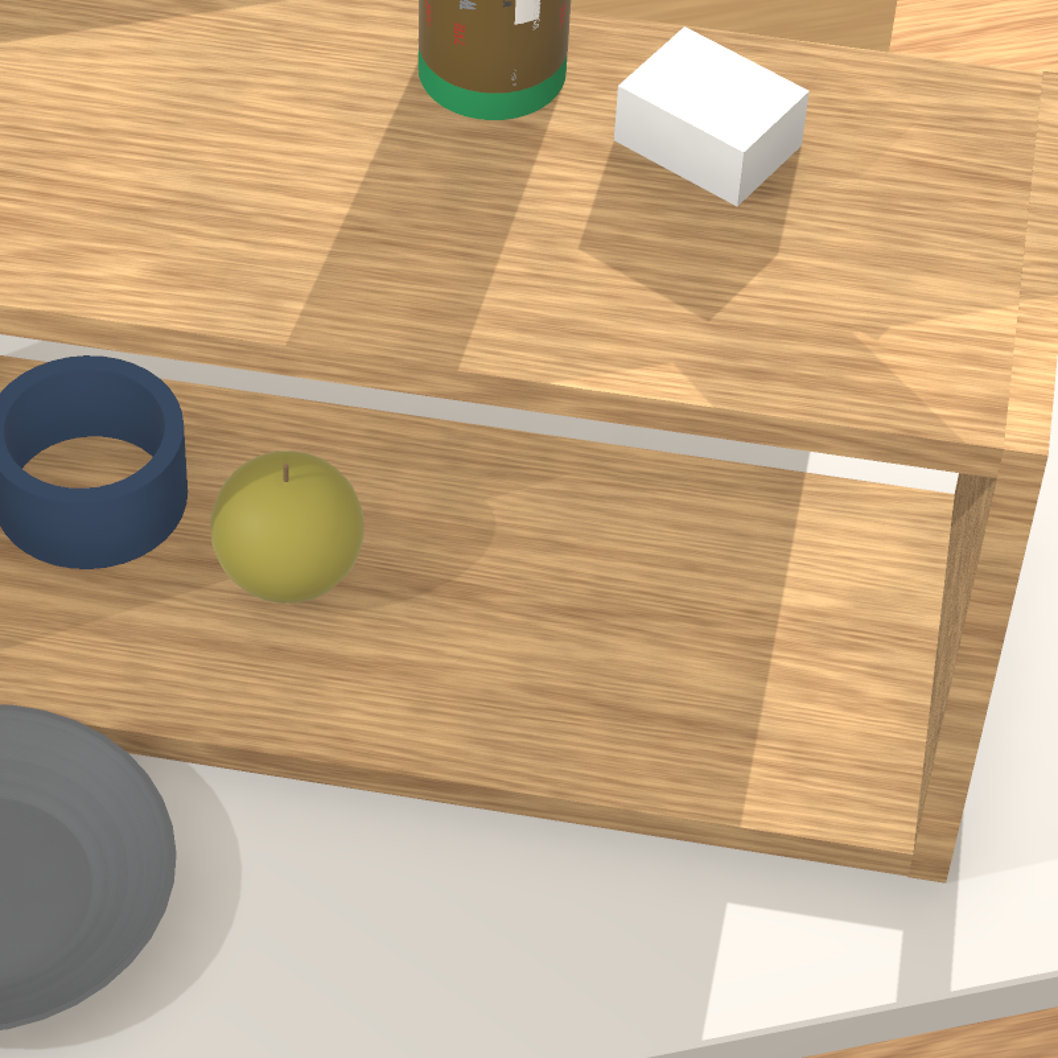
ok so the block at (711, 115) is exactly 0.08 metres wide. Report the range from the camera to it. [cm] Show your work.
Real span ≈ 8.0 cm (from the question)
Opposite edges: (633, 74), (788, 157)
Span in the image = √((788 − 633)² + (157 − 74)²) = 176 px
Focal length ≈ 3370 px
Distance from the camera = focal length × real span ÷ span in the image = 3370 × 8.0 ÷ 176 = 153.2 cm
